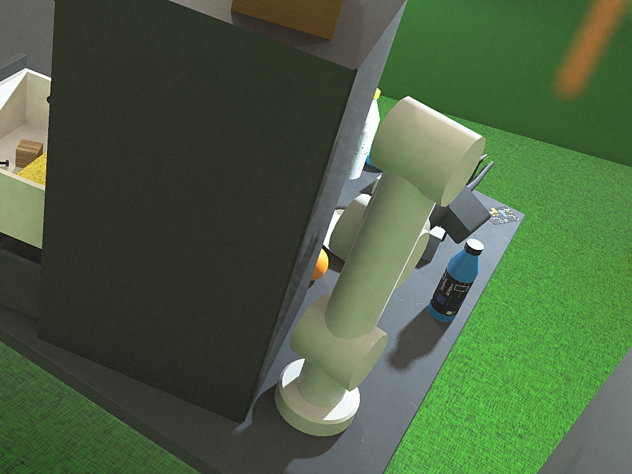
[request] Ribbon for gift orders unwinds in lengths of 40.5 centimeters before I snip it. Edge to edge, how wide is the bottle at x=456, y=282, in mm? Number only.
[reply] 52
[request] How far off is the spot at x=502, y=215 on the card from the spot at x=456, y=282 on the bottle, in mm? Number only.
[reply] 462
